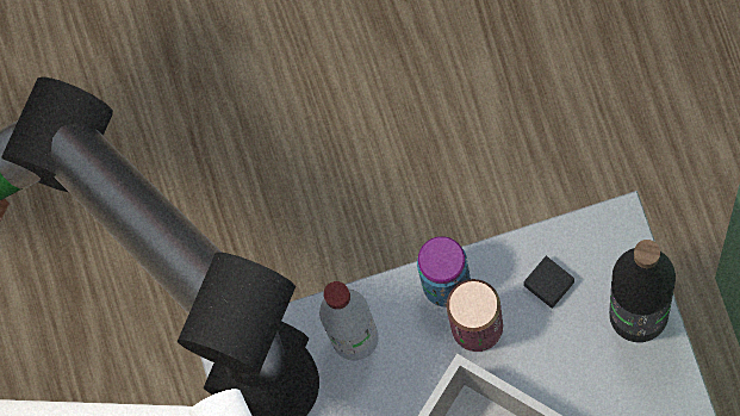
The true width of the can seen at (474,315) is 6 centimeters.
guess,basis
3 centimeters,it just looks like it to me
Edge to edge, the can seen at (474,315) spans 6 centimeters.
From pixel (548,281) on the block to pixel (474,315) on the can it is 15 centimeters.
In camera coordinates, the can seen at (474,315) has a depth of 268 centimeters.
